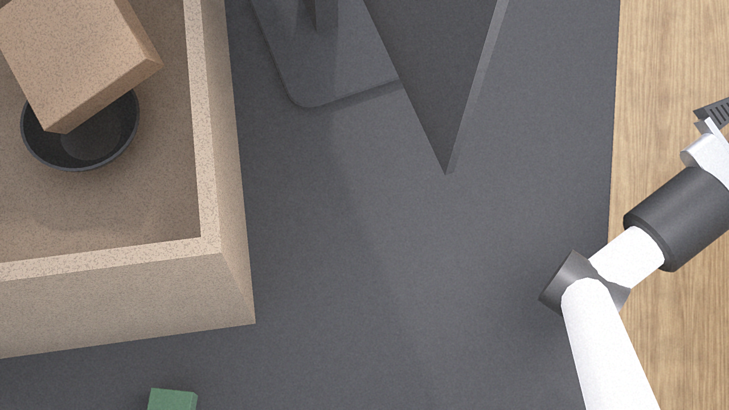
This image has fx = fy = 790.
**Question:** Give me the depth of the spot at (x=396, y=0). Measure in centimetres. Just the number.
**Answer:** 61.5

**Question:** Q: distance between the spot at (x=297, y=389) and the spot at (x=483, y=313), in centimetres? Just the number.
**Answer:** 19

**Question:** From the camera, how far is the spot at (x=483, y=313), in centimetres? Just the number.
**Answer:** 75.3

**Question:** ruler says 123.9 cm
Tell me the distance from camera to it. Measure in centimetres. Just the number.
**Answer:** 123.9

